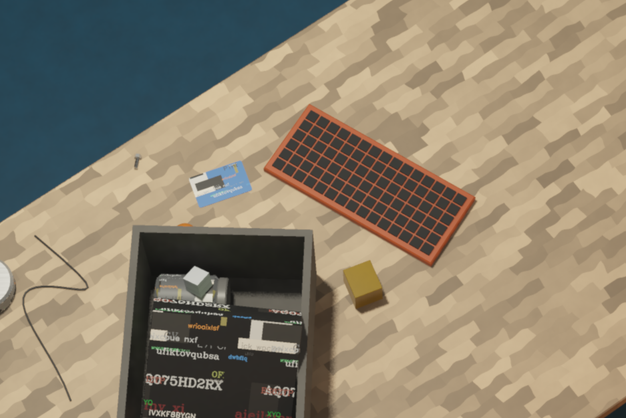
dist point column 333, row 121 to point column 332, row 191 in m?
0.12 m
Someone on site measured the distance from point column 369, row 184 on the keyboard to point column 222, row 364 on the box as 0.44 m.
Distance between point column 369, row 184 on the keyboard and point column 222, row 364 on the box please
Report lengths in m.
0.44 m
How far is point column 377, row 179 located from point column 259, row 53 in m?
1.11 m
